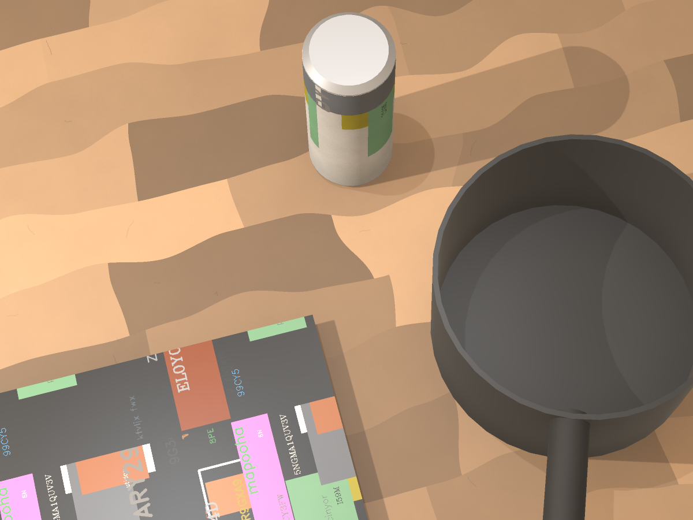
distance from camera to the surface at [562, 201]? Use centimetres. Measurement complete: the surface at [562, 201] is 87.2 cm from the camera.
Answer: 87.2 cm.
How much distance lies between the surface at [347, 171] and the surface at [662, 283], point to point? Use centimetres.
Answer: 17.7 cm.
